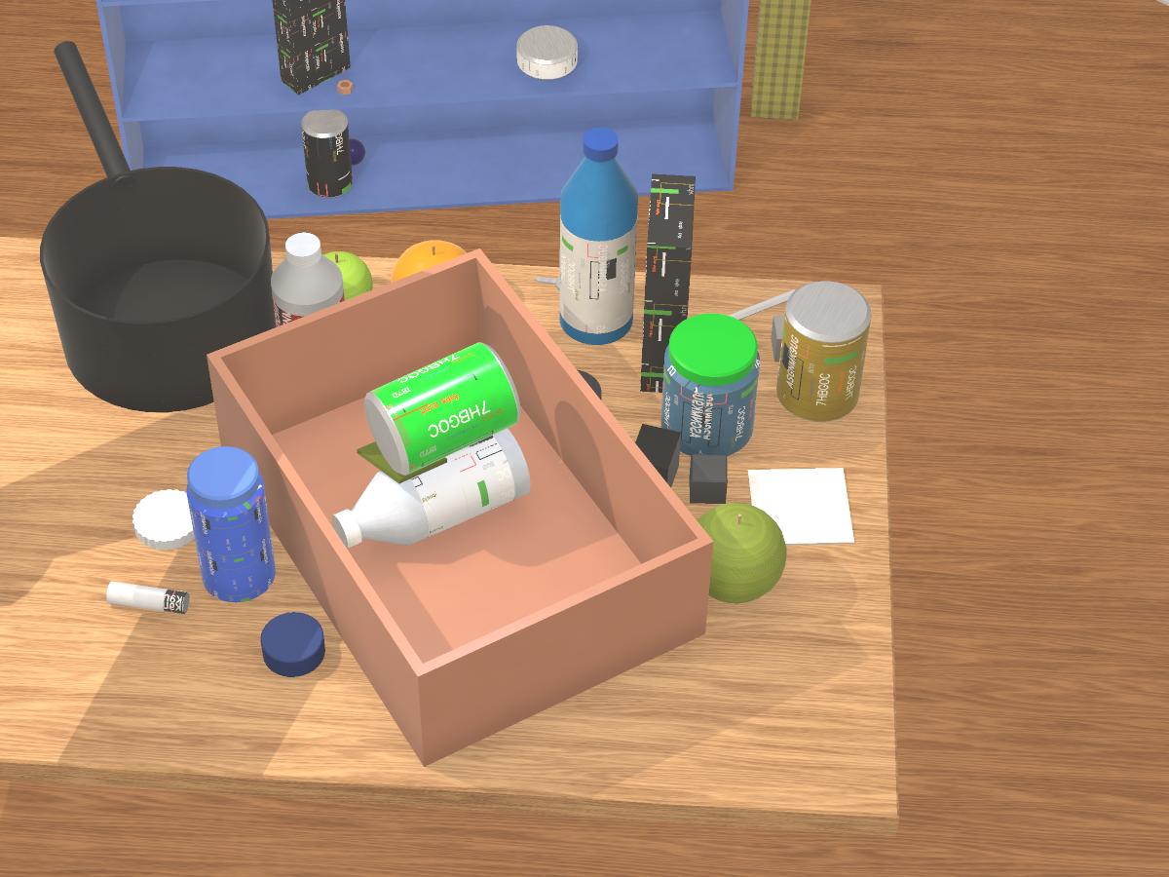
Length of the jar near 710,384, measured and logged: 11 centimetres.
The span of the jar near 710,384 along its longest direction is 11 centimetres.
